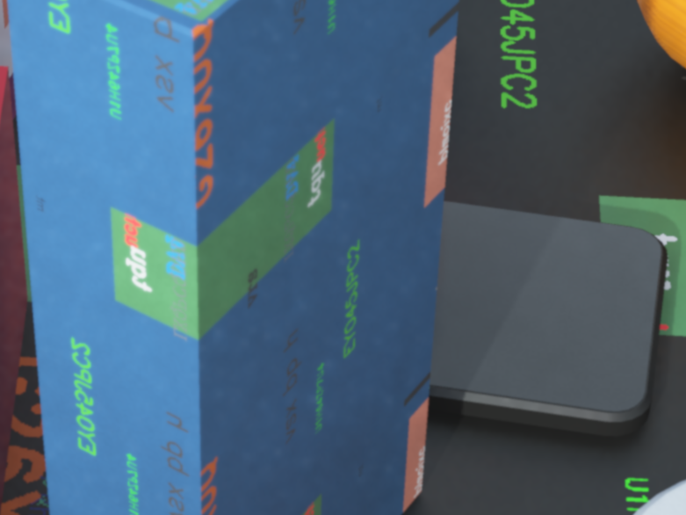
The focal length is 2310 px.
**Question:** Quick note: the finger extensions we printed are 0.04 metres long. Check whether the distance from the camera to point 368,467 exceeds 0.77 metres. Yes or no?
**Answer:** no

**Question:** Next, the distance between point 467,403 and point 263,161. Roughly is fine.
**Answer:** 0.17 metres

